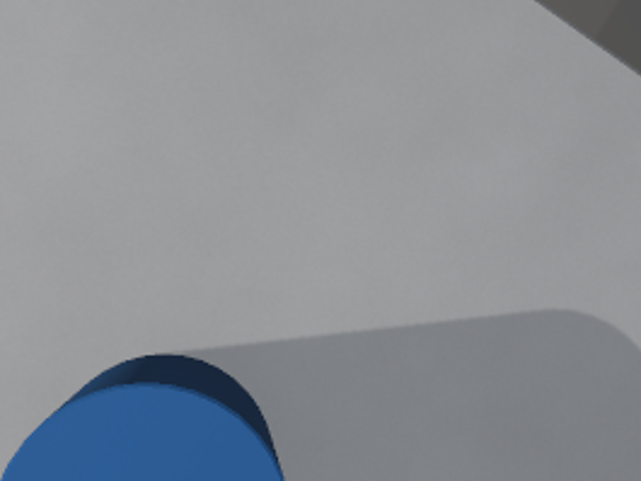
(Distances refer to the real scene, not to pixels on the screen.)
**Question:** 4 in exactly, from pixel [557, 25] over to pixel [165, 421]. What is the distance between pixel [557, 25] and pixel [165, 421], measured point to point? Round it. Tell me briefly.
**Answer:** 4 in

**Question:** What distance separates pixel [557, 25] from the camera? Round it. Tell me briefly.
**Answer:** 5 in from the camera.

